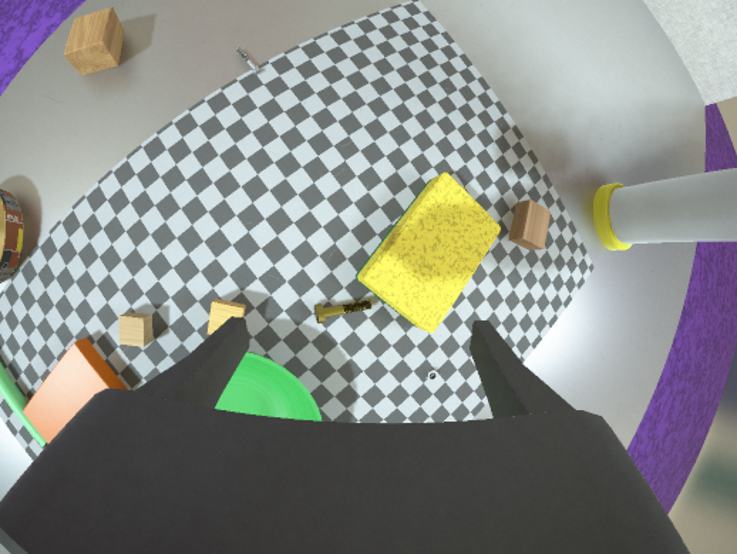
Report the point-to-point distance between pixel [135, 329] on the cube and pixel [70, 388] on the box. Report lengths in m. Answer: 0.086
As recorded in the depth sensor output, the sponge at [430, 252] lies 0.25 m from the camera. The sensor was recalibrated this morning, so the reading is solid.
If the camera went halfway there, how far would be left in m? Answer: 0.125
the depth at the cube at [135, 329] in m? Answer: 0.199
